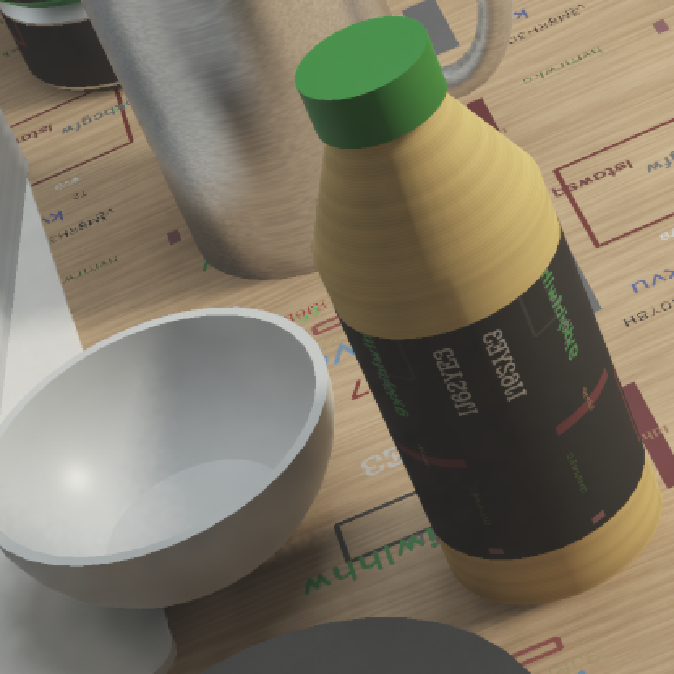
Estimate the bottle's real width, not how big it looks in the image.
5.2 cm
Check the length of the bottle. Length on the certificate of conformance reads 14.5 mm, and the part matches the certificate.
Roughly 14.5 cm. The 14.5 mm figure must have the wrong number or unit.
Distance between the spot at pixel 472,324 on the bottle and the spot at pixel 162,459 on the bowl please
15.2 cm
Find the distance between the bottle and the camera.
59.4 cm
